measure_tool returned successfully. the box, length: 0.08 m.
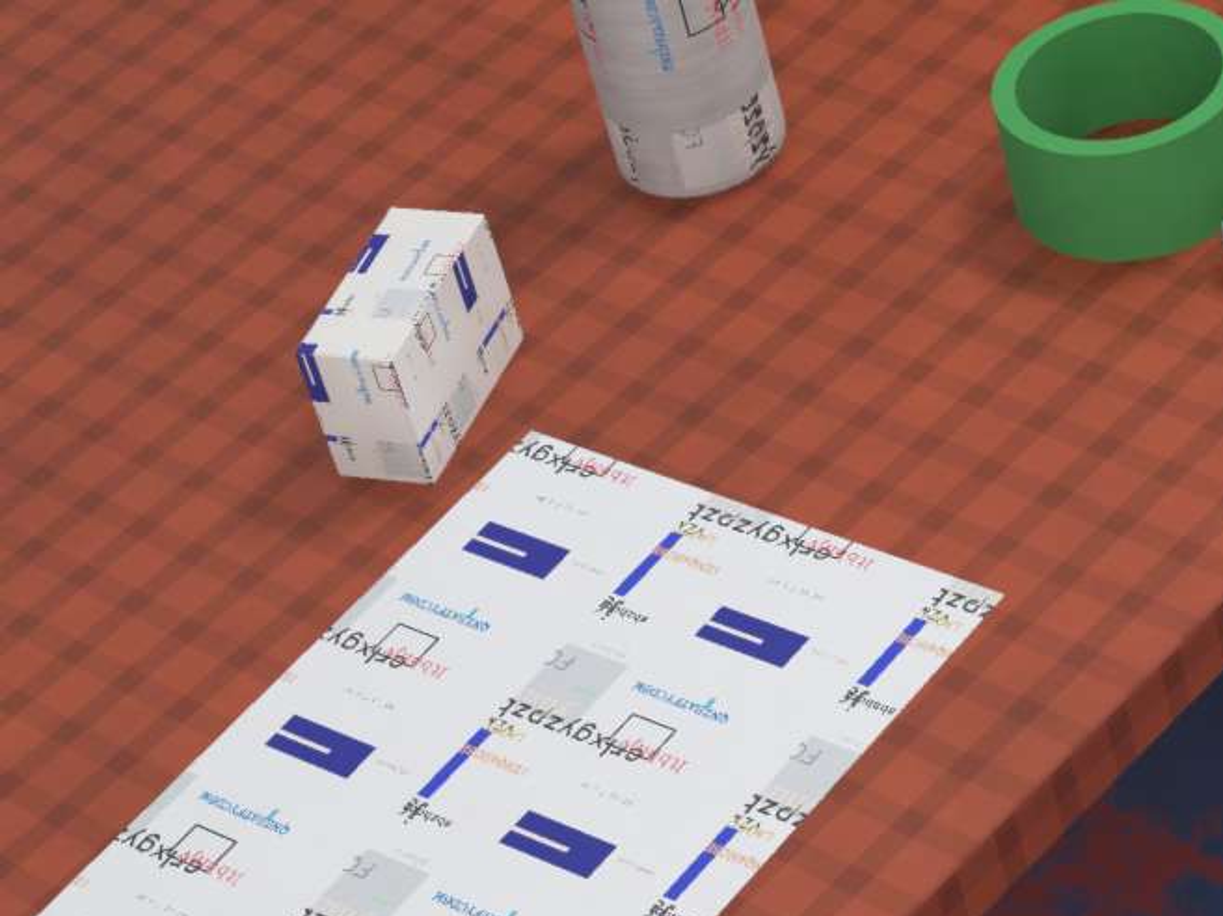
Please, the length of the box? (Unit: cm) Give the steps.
Real span: about 8.0 cm (your figure)
So the length is 8.0 cm.
